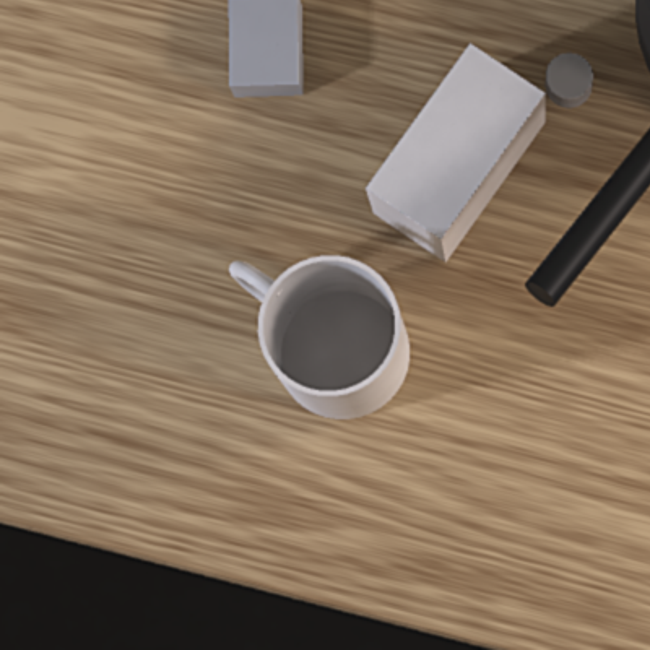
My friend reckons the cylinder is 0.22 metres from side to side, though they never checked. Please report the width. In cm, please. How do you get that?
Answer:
Distance from the camera ≈ 151.4 cm
Endpoints: (546, 80), (592, 80)
Apparent span = 592 − 546 = 46 px
Focal length ≈ 2380 px
Real span = distance from the camera × apparent span / focal length = 151.4 × 46 / 2380 = 2.9 cm
